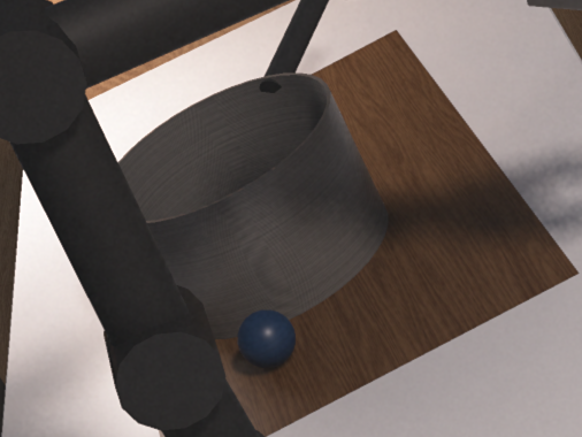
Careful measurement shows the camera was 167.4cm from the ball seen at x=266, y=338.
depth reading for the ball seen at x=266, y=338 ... 167.4cm
